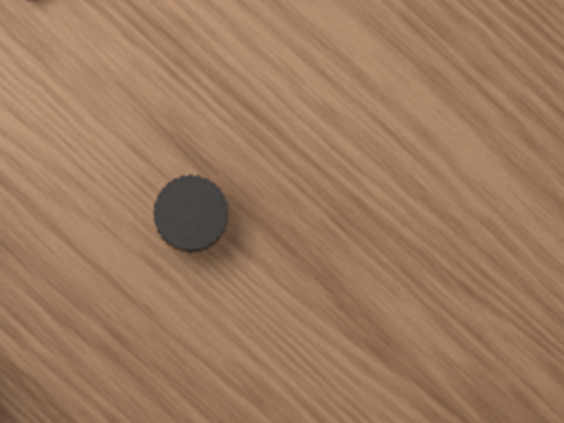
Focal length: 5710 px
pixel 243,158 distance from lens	2.9 m
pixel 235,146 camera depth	2.9 m
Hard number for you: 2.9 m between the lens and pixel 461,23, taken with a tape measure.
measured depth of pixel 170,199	2.9 m
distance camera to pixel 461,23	2.9 m
